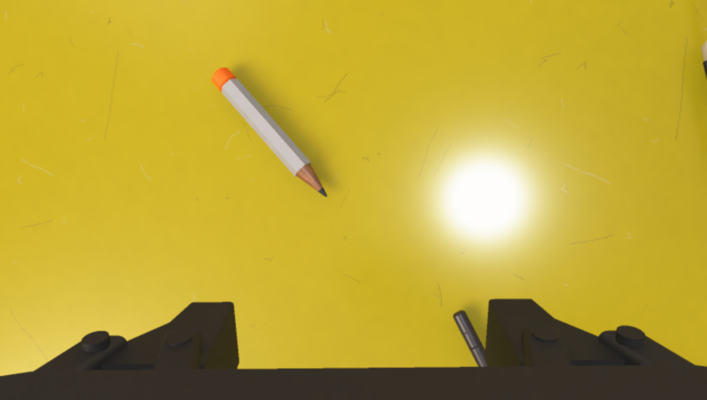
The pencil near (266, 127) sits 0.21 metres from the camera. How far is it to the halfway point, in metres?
0.105 metres
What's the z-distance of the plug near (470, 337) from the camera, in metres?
0.195 metres
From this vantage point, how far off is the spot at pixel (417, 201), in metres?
0.208 metres
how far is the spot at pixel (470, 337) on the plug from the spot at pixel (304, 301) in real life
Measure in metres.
0.068 metres
